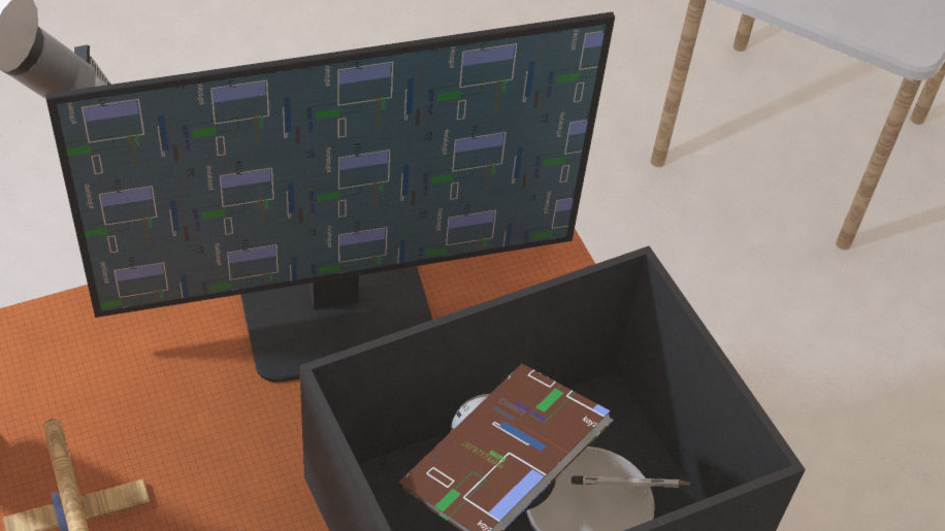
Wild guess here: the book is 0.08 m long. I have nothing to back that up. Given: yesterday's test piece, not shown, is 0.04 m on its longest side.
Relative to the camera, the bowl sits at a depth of 1.67 m.
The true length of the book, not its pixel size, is 0.18 m.
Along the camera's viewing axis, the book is 1.48 m out.
